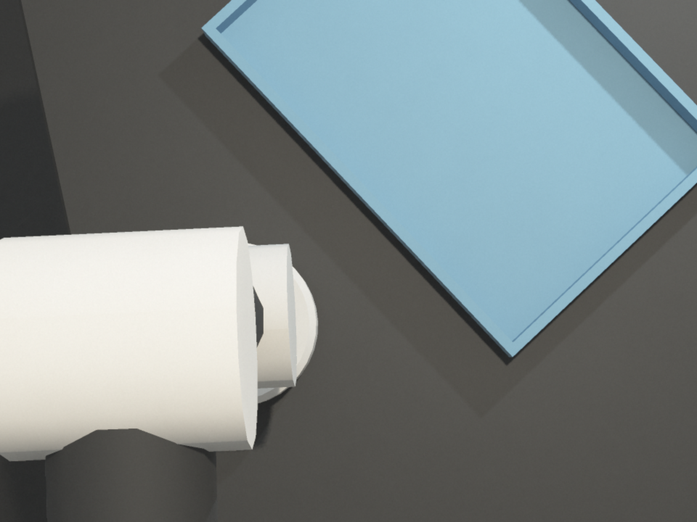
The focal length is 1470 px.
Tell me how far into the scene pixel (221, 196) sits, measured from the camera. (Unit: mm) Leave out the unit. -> 924
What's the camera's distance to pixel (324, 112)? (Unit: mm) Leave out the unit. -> 923
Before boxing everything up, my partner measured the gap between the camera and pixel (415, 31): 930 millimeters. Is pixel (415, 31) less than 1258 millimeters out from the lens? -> yes
